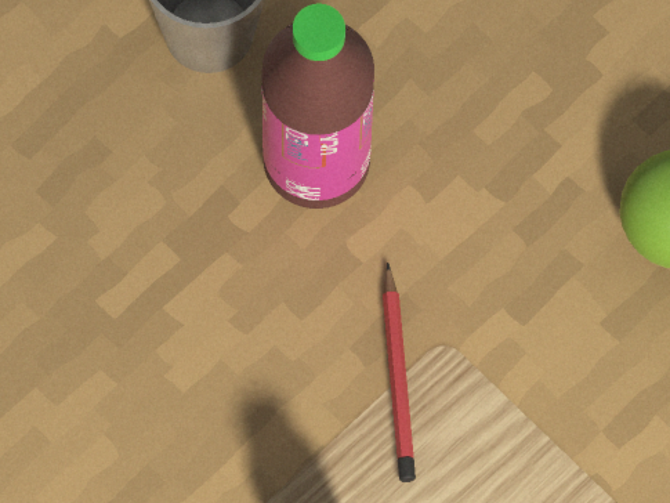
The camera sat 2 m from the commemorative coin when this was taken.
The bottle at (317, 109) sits 2.7 m from the camera.
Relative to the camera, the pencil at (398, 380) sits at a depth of 2.8 m.
